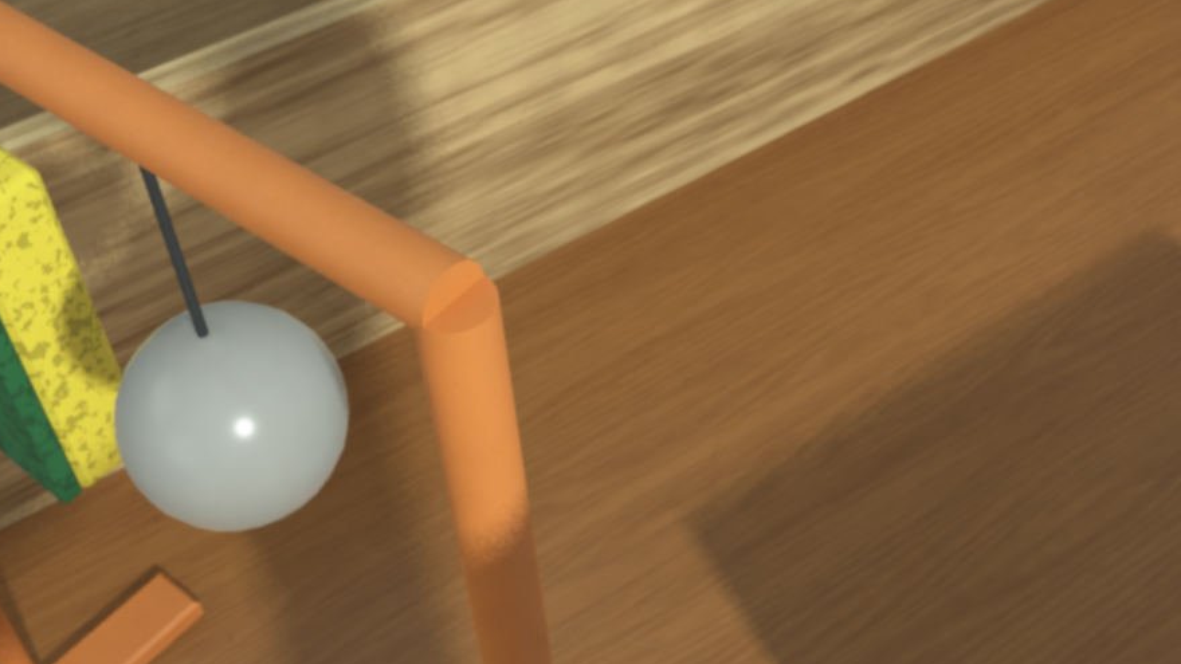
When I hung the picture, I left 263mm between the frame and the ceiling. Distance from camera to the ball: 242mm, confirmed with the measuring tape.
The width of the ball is 39mm.
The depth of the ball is 242mm.
